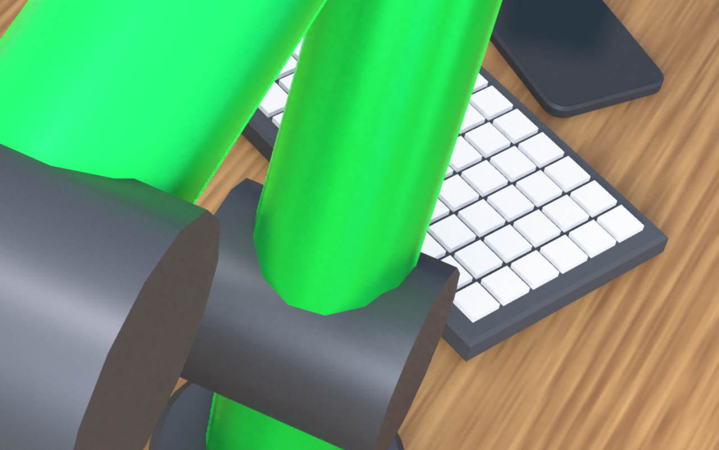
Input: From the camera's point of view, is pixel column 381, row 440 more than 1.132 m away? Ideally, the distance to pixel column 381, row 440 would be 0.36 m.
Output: no
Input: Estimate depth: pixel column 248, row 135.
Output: roughly 1.09 m
